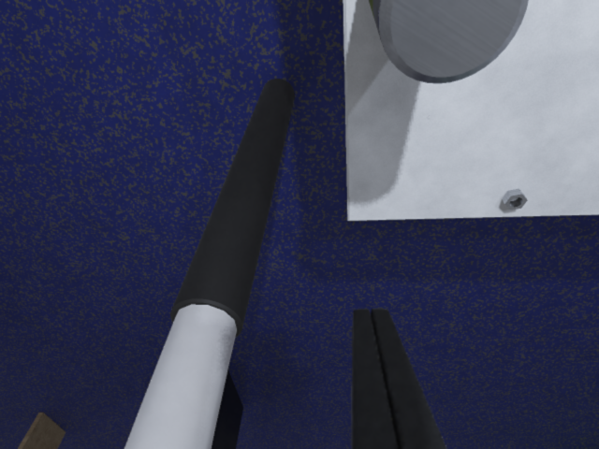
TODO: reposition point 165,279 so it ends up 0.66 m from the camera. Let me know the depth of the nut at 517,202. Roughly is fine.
Around 0.34 m.
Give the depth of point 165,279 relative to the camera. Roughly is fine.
It's roughly 1.57 m from the lens.
